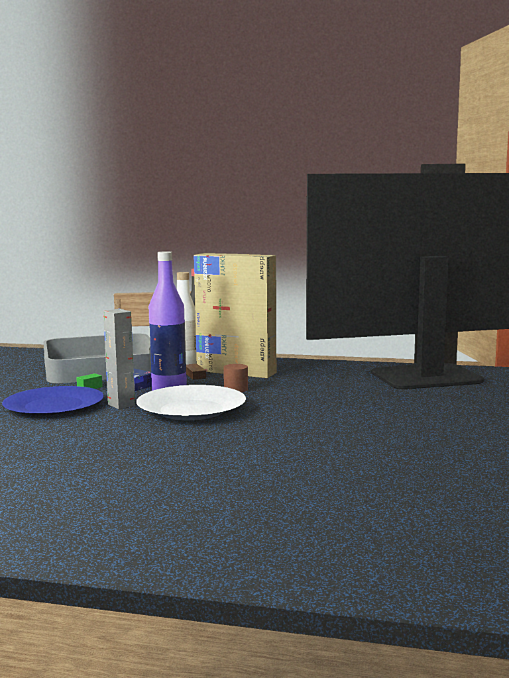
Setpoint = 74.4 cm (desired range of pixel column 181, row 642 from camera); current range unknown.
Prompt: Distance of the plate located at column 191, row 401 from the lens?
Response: 152.1 cm.

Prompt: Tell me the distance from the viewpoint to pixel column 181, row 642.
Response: 229.7 cm.

